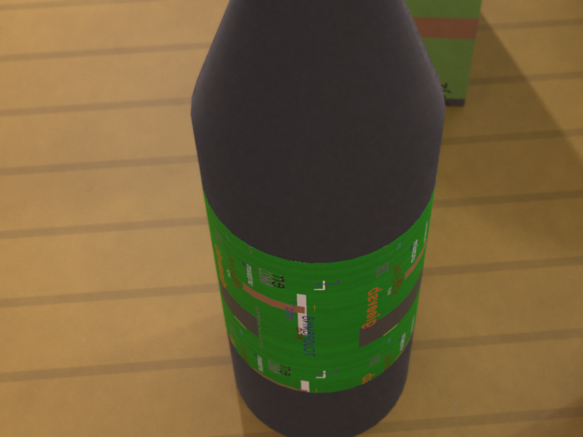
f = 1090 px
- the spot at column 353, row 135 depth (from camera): 23 cm
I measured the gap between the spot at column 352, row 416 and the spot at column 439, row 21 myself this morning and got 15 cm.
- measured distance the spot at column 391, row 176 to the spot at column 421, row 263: 6 cm
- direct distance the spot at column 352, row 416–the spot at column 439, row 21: 15 cm
